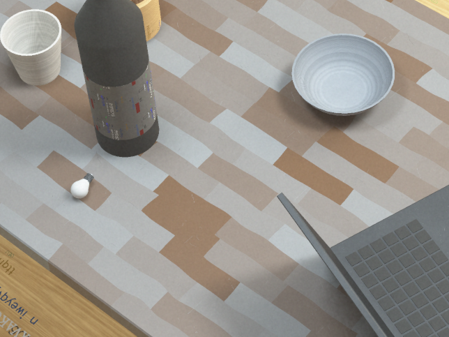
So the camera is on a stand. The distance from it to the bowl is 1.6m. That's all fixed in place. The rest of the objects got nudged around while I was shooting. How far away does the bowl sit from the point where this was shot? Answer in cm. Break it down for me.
Distance ≈ 160.0 cm (as stated)
So the depth is 160.0 cm.
